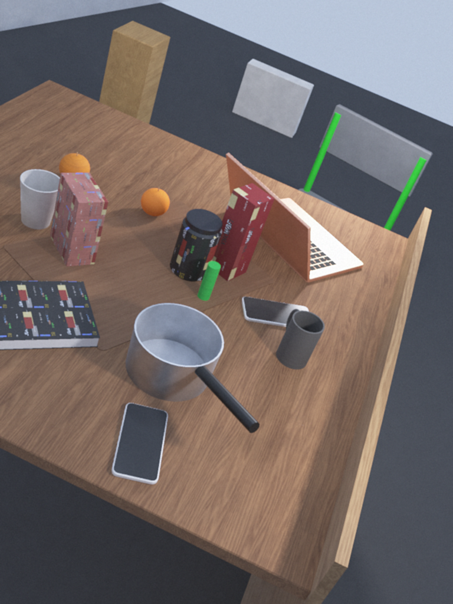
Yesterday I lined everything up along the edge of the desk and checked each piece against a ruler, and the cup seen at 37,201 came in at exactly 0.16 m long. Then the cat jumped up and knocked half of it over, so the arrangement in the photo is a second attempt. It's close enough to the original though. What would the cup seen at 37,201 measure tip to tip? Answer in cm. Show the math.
Real span = 16.0 cm (given)
Answer: 16.0 cm
